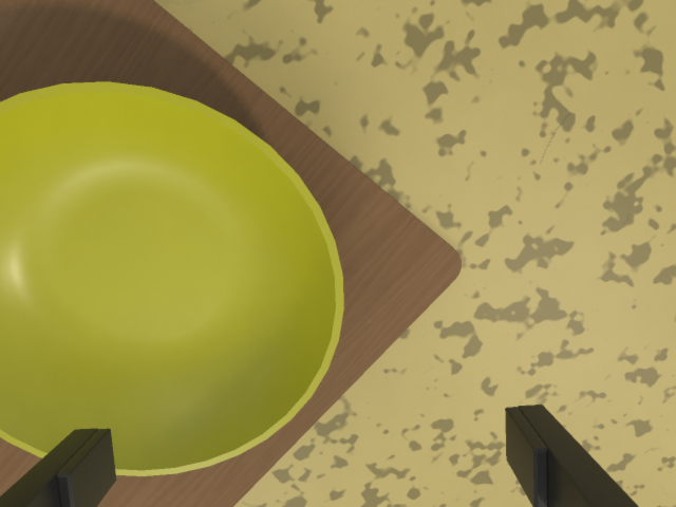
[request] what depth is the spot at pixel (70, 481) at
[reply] 102 millimeters
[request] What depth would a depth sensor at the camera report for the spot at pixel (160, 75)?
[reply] 219 millimeters
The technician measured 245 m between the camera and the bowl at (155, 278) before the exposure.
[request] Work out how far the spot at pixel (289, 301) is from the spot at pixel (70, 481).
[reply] 143 millimeters
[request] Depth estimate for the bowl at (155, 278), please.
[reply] I think there's been a mix-up: it looks like 245 millimeters, not 245 m.
